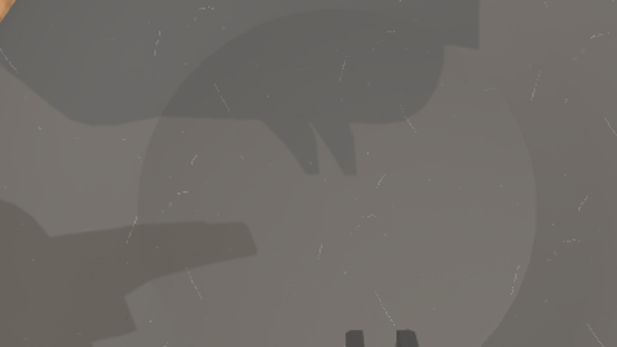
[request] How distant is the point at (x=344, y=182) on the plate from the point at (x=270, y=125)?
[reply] 28 millimetres
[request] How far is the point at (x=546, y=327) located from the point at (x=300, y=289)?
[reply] 68 millimetres
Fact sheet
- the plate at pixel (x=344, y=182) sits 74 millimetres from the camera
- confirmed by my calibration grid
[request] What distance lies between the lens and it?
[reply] 74 millimetres
